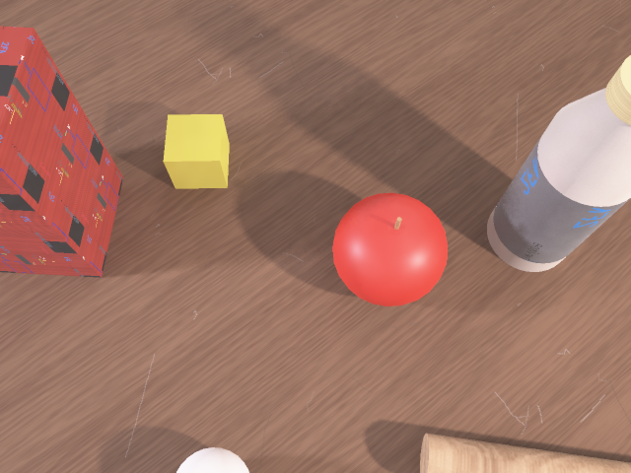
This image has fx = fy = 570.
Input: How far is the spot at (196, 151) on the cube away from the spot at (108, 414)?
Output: 160mm
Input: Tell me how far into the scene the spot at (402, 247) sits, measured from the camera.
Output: 298mm
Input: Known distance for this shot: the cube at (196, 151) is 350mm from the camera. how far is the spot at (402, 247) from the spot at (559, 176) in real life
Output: 83mm
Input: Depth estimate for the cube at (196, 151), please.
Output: 350mm
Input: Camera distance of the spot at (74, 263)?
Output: 331mm
